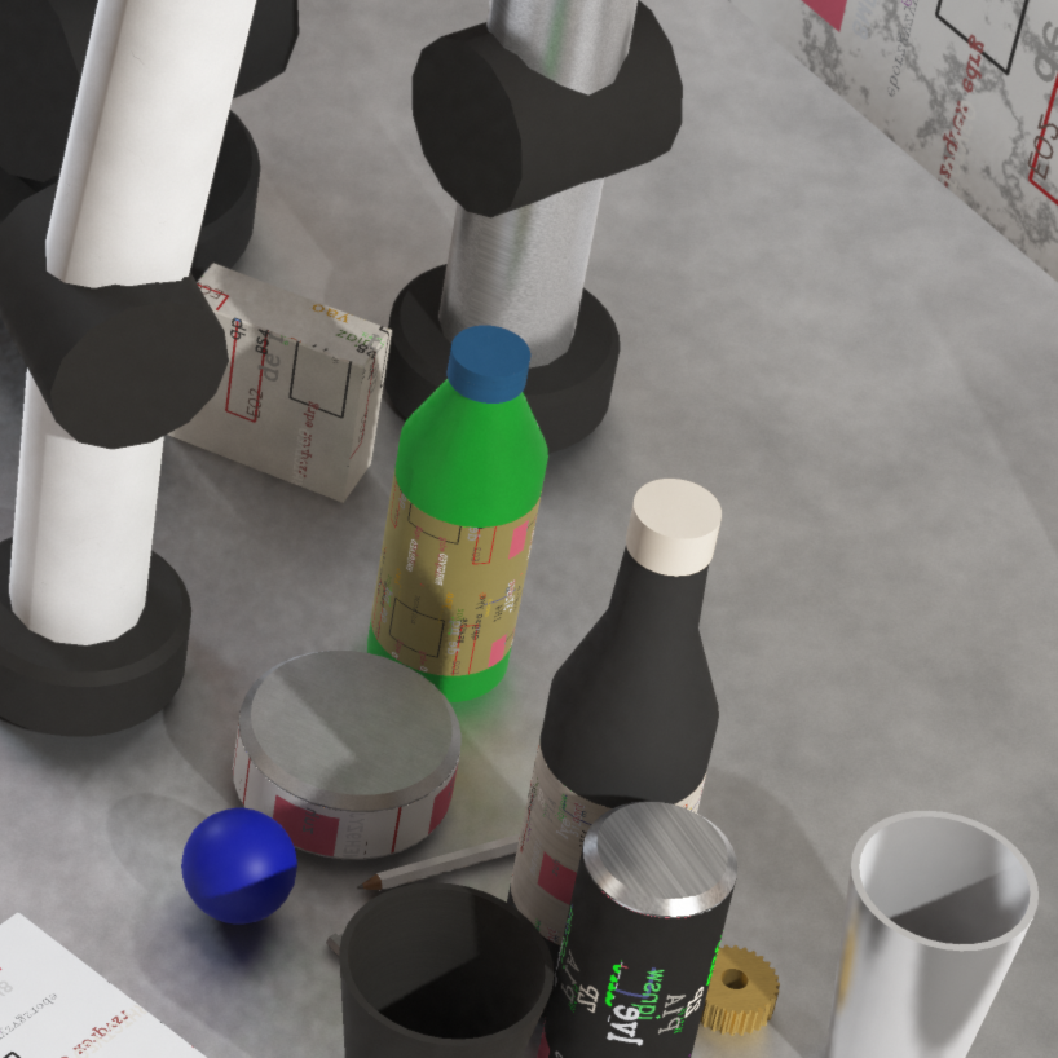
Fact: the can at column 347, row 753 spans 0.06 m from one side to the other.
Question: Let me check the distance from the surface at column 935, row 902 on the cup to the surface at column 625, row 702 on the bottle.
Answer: Straight line: 0.12 m.

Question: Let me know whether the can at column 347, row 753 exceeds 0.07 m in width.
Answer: No.

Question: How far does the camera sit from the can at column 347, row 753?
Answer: Depth: 1.17 m.

